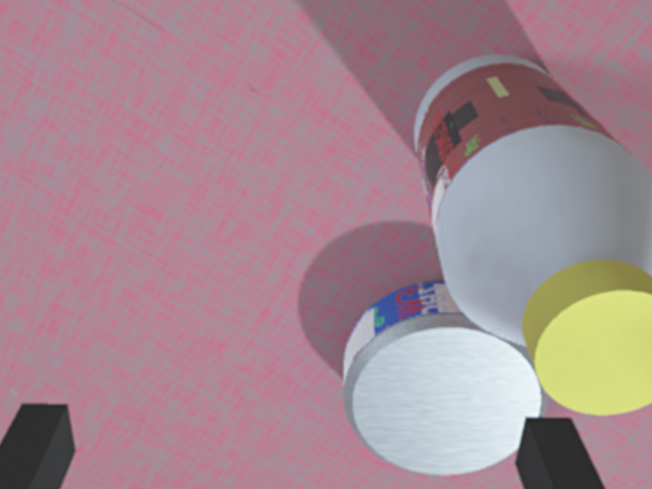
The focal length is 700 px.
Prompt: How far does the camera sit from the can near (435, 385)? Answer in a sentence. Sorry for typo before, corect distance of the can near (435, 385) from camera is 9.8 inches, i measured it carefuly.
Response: The camera sees the can near (435, 385) at a depth of 9.8 inches.

